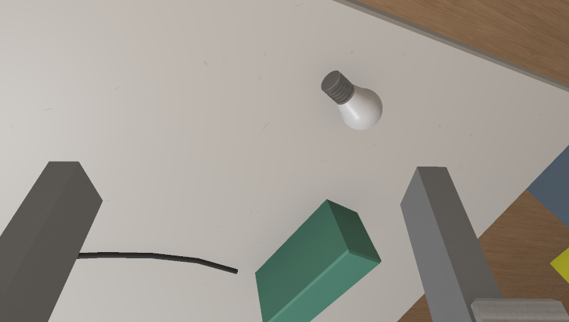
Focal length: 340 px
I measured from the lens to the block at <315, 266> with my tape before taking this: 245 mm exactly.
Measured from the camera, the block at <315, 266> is 245 mm away.
